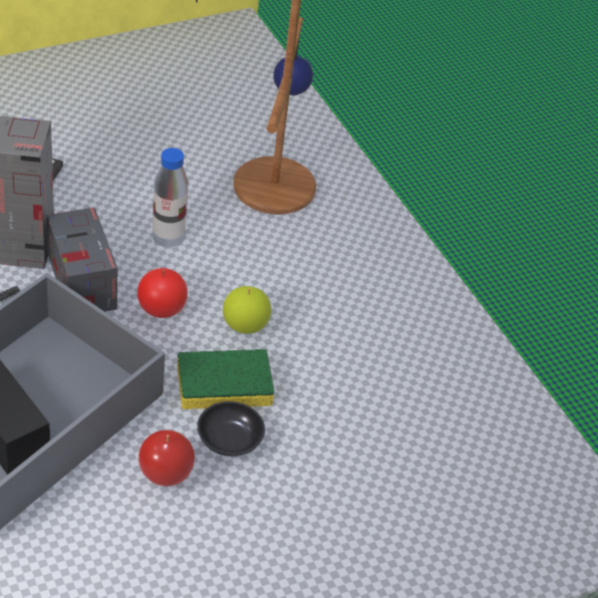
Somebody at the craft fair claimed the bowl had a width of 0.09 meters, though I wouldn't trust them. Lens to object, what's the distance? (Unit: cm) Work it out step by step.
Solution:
Actual size ≈ 8.0 cm
Edge pixels: (197, 428), (264, 428)
Size in pixels = 264 - 197 = 67 px
Focal length ≈ 1360 px
Depth = focal length × actual size / size in pixels = 1360 × 8.0 / 67 = 162.4 cm
